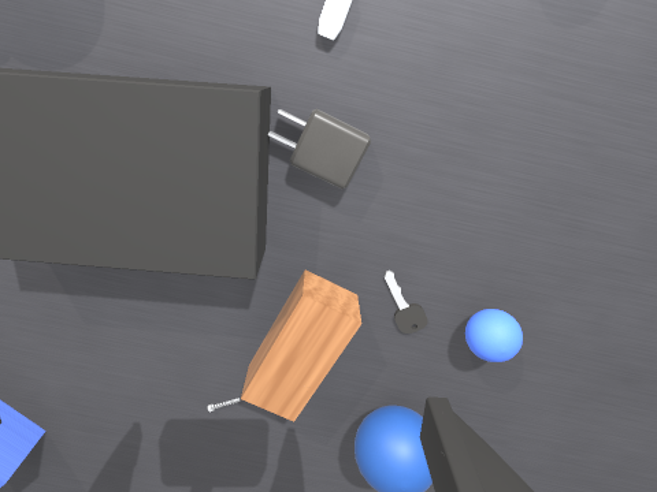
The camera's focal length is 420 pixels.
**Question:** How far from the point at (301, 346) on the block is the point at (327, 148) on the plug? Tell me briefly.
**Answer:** It comes to 115 millimetres.

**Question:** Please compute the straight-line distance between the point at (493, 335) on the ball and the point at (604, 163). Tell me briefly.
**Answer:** They're about 113 millimetres apart.

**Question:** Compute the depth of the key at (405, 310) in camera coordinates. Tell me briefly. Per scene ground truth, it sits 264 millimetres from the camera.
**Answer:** The depth is 264 millimetres.

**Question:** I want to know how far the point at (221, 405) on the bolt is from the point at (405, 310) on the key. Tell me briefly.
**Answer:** 147 millimetres

